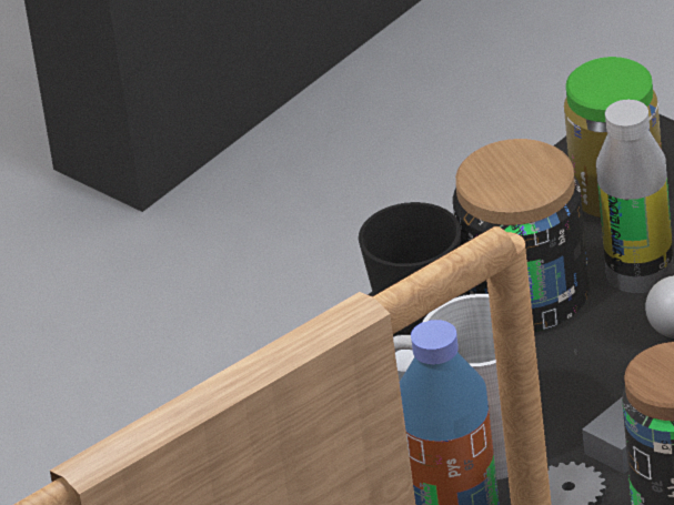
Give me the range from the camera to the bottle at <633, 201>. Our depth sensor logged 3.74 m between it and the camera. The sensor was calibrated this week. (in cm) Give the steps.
Distance = 374.0 cm (from the question)
So the depth is 374.0 cm.
